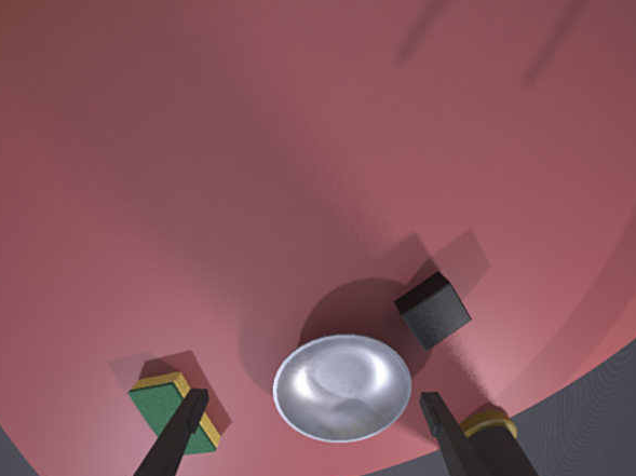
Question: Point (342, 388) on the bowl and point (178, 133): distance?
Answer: 28.3cm

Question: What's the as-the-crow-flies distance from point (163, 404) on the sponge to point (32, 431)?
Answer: 33.6cm

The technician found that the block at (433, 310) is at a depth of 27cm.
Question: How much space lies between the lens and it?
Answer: 27cm

